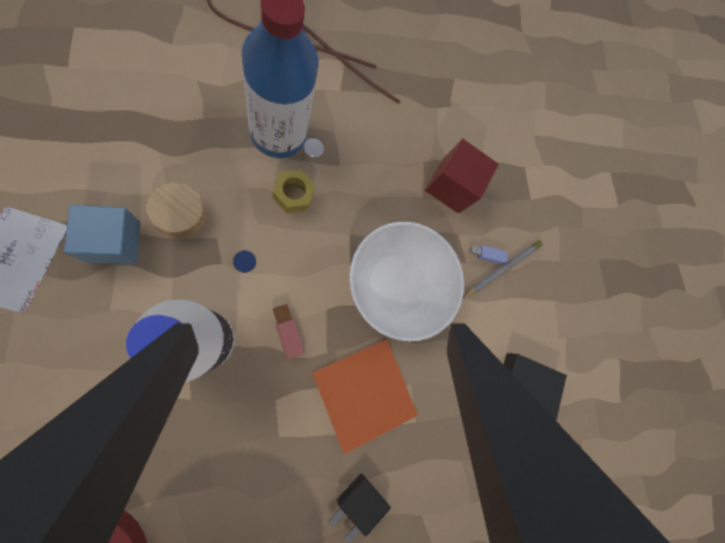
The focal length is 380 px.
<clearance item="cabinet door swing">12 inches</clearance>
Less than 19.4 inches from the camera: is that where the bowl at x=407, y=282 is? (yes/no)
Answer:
yes
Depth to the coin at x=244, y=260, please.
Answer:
The range from the camera to the coin at x=244, y=260 is 15.2 inches.
